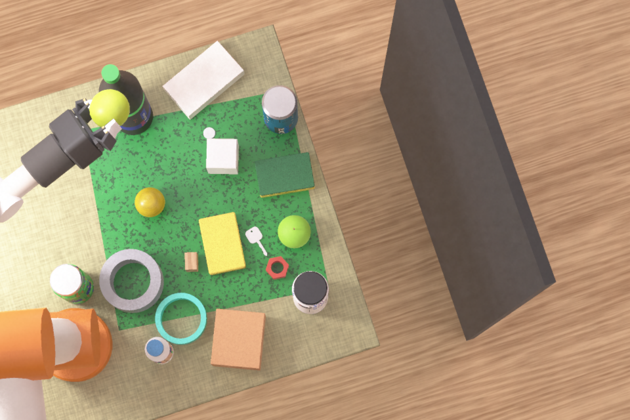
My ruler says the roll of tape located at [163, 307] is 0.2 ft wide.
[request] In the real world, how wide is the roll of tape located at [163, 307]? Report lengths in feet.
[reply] 0.2 ft wide.
